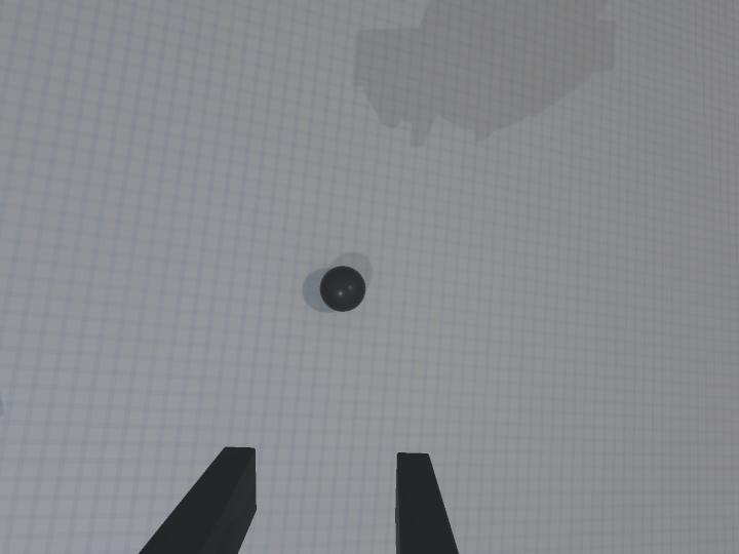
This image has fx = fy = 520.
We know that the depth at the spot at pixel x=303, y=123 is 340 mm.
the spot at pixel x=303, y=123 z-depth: 340 mm
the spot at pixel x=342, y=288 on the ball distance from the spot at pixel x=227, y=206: 87 mm
